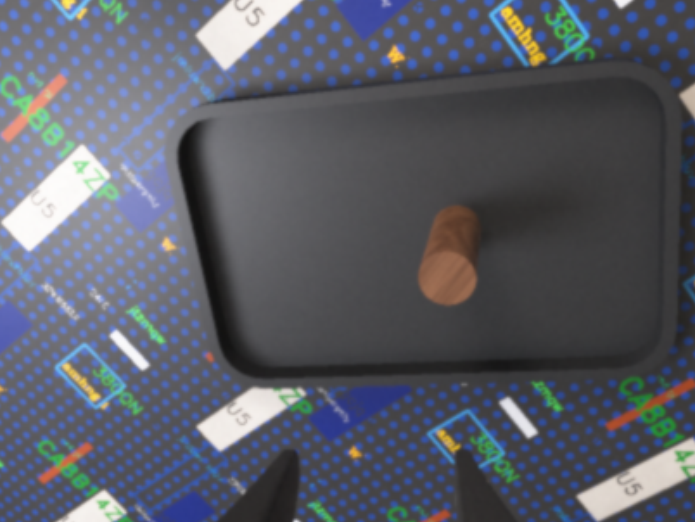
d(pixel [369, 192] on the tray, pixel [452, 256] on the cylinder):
9 cm
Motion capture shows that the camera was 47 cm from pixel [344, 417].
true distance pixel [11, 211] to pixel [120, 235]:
7 cm
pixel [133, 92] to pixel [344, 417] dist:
24 cm
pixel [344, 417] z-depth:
47 cm
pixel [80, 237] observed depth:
46 cm
